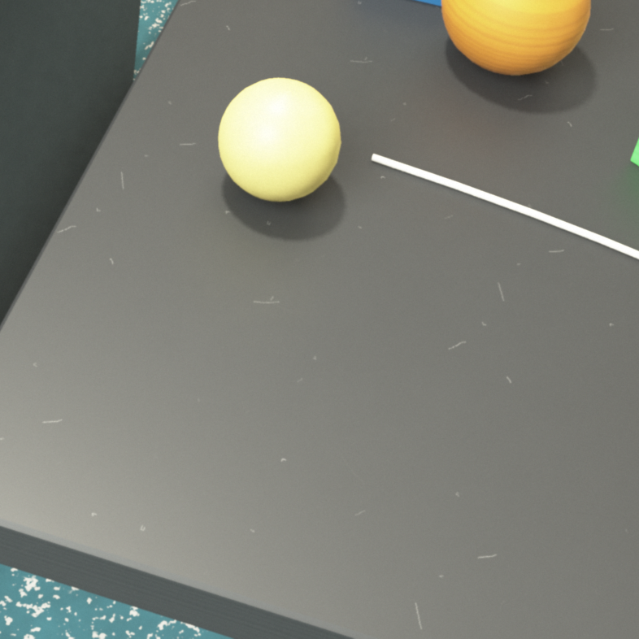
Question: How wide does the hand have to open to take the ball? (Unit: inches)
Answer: ~2.2 in.

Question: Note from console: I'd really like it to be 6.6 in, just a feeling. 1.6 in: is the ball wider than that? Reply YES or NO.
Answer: YES.

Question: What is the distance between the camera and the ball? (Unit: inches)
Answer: ~29.3 in.

